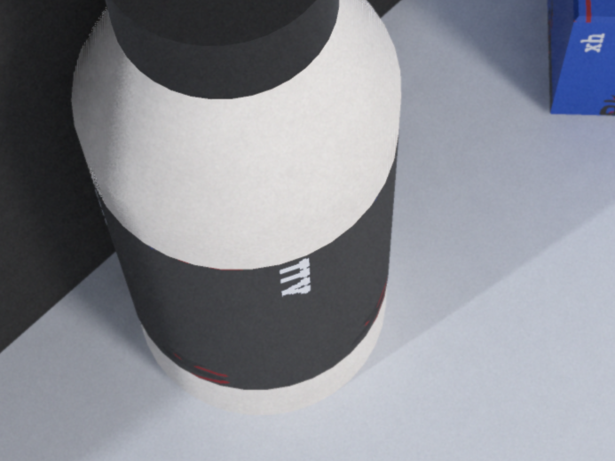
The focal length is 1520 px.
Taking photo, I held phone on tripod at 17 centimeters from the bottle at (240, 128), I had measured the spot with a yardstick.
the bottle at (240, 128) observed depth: 17 centimeters.
